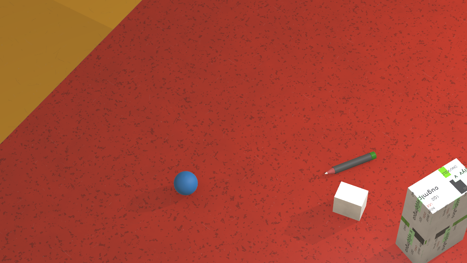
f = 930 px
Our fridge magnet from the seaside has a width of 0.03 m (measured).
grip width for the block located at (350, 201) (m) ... 0.05
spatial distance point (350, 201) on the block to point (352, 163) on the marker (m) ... 0.11
